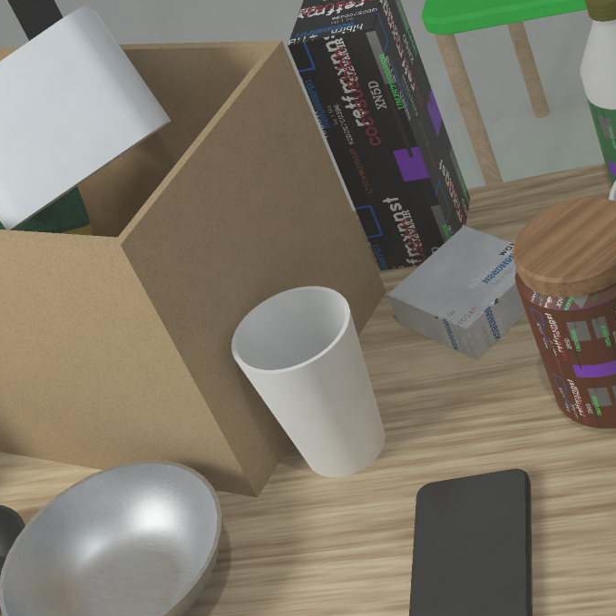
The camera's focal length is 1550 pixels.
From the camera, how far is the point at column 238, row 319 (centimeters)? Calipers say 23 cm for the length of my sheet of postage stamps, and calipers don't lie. 98.1 cm
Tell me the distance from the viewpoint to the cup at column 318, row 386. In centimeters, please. 94 cm
